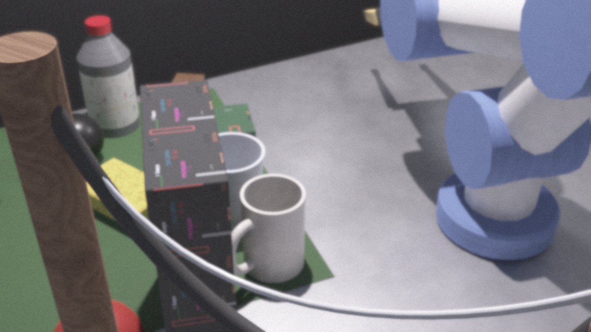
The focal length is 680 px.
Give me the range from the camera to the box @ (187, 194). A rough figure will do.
50 centimetres
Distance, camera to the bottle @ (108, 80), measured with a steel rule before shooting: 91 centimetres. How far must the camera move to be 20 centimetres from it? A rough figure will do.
71 centimetres
